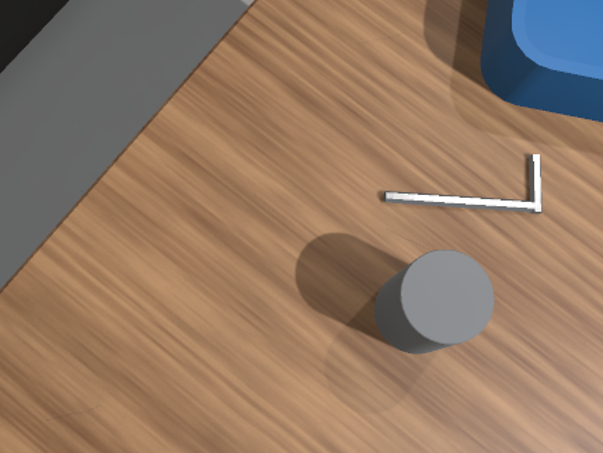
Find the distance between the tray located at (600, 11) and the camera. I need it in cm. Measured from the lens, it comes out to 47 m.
47 m can't be right. It looks like about 46.8 cm.
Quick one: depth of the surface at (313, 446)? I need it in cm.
Roughly 40.9 cm from the viewpoint.
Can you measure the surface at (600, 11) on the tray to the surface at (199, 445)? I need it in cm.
I get 29.7 cm.
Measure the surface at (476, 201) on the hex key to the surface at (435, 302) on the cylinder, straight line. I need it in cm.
It's about 8.5 cm.
